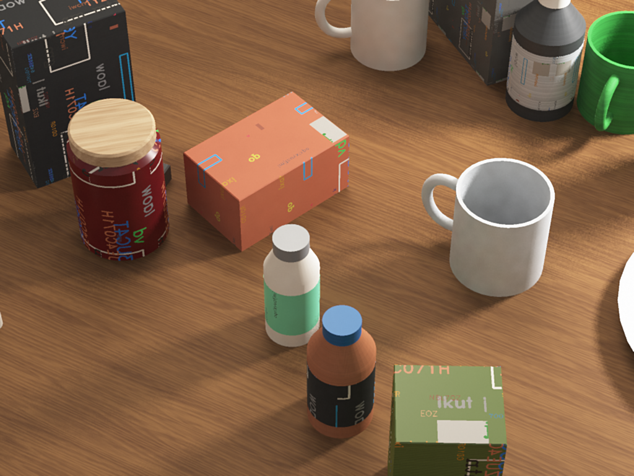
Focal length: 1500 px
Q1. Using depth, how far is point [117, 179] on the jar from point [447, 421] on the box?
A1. 37 centimeters

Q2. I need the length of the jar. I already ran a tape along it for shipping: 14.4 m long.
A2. Roughly 14.4 centimeters. The 14.4 m figure must have the wrong number or unit.

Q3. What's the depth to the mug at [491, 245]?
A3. 125.5 centimeters

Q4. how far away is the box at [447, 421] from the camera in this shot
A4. 105.1 centimeters

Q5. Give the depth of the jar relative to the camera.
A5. 124.8 centimeters

